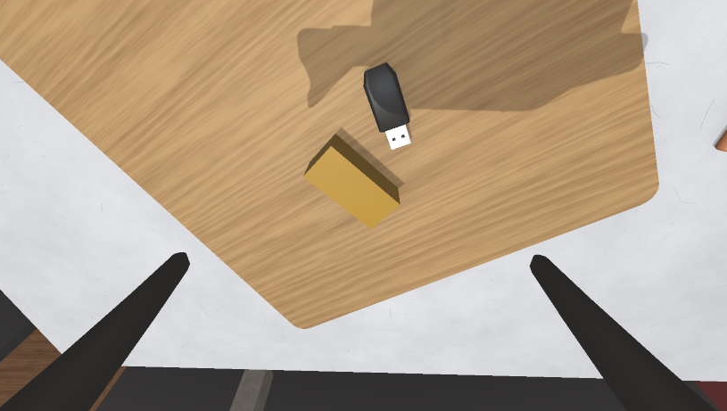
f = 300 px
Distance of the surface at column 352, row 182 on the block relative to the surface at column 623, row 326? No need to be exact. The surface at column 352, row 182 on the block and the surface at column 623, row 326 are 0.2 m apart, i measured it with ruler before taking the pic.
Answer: 0.2 m
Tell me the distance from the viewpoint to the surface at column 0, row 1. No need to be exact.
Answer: About 0.11 m
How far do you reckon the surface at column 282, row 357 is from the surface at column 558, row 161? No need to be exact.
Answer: About 0.22 m
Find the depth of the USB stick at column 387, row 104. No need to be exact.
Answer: About 0.12 m
